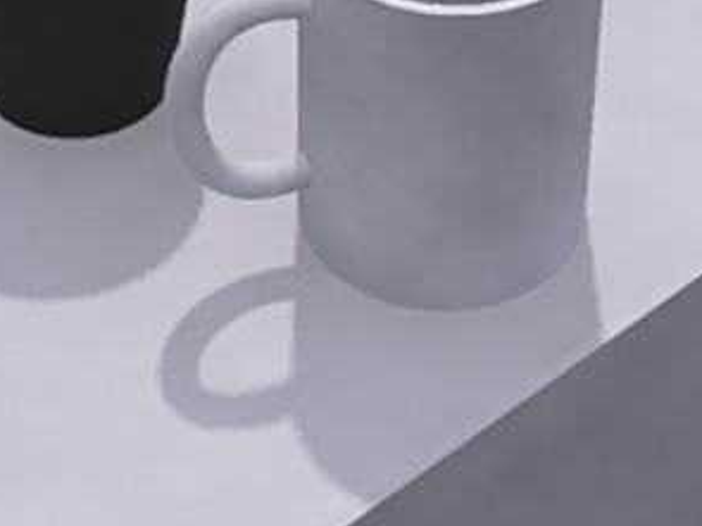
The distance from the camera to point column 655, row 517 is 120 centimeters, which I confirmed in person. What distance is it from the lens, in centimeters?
120 centimetres, as you mentioned.
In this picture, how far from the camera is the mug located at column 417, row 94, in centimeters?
That's 104.5 centimetres.
